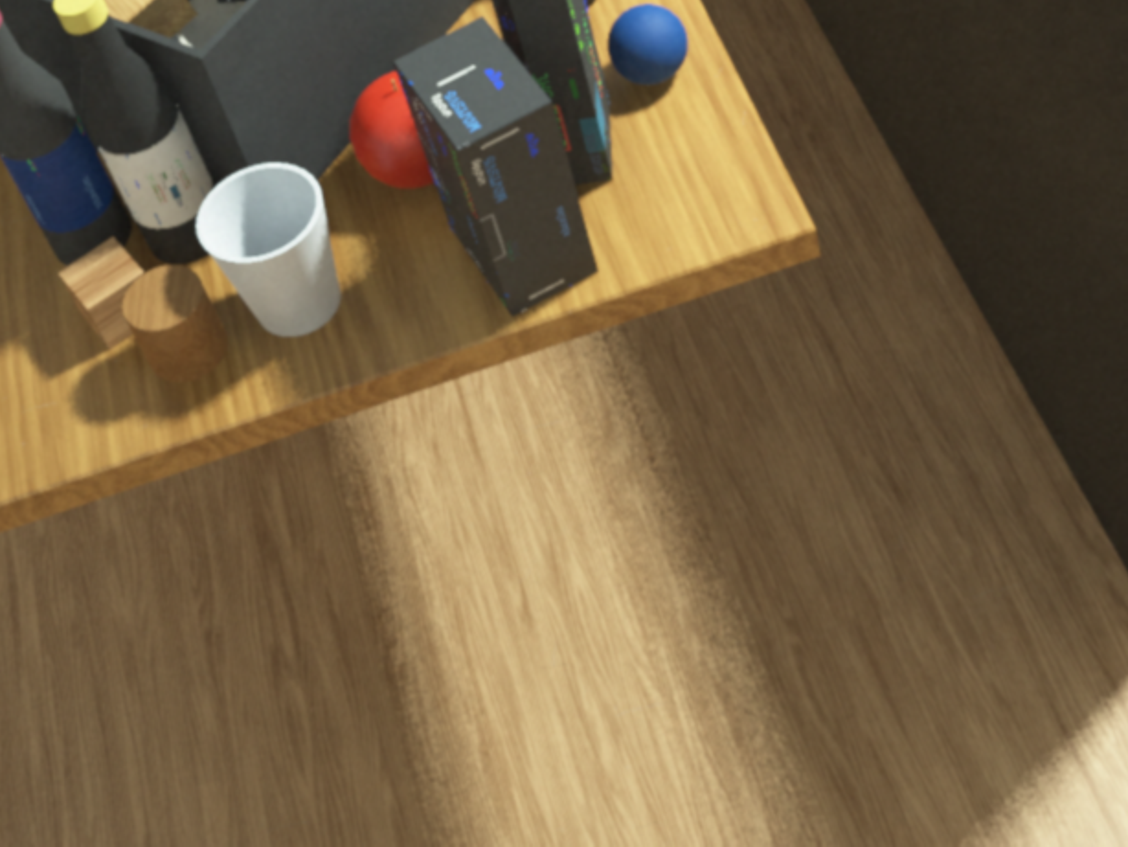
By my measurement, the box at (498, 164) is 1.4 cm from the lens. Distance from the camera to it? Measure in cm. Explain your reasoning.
1.4 cm can't be right, so I'll go by the picture.
Physical size ~ 18.8 cm
Opposite edges: (454, 30), (547, 297)
Size in pixels = sqrt((547 - 454)**2 + (297 - 30)**2) = 283 px
Focal length ~ 2140 px
Distance from the camera = focal length * physical size / size in pixels = 2140 * 18.8 / 283 = 142.2 cm
